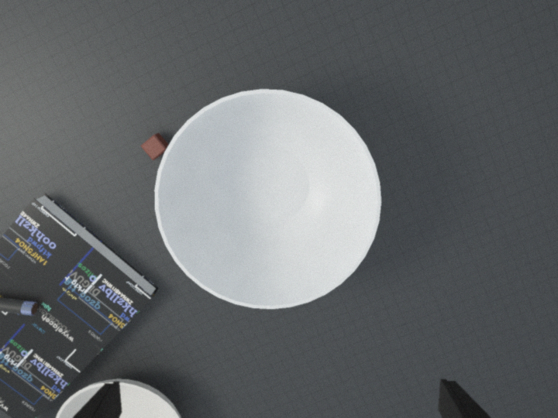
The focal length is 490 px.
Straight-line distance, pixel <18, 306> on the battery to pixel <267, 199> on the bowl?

approximately 286 mm

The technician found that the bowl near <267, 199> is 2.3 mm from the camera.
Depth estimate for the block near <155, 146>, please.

approximately 487 mm

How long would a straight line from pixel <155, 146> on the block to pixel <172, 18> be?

approximately 125 mm

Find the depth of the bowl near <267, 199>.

Roughly 514 mm. The 2.3 mm figure must have the wrong number or unit.

